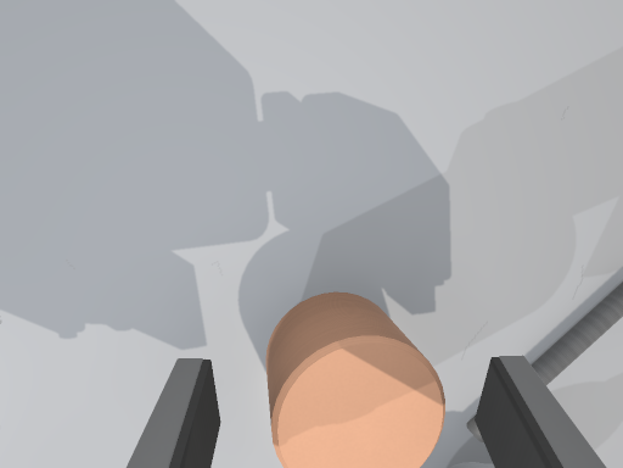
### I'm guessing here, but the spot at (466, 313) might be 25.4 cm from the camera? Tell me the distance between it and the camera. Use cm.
13.6 cm.

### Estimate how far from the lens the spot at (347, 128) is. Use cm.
Roughly 11.9 cm.

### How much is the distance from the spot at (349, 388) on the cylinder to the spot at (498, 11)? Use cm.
They're about 11.5 cm apart.

